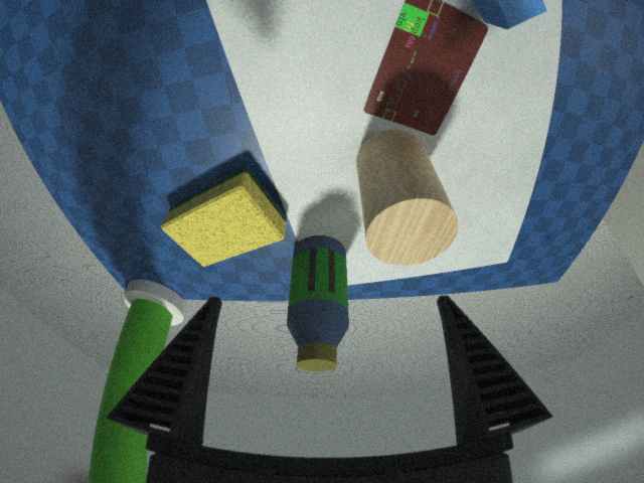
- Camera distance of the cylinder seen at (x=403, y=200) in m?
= 0.135
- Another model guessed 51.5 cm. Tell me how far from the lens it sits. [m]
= 0.135
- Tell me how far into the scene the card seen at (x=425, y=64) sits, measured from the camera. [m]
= 0.148
